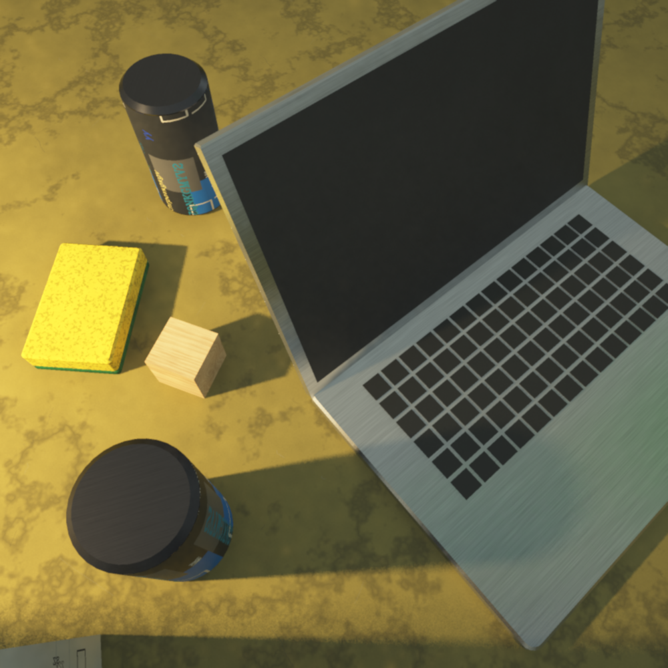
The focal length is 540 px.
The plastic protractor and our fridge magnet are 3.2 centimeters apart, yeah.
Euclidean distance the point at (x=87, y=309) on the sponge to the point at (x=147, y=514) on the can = 21.8 centimeters
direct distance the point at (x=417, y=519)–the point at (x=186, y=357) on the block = 20 centimeters
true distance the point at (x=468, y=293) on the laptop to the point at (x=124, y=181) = 33.9 centimeters
